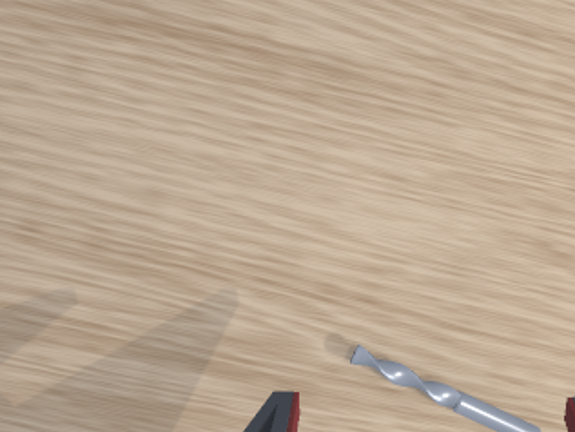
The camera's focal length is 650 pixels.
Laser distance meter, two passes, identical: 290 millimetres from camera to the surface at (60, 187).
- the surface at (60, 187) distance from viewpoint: 290 millimetres.
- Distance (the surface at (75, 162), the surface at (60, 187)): 12 millimetres.
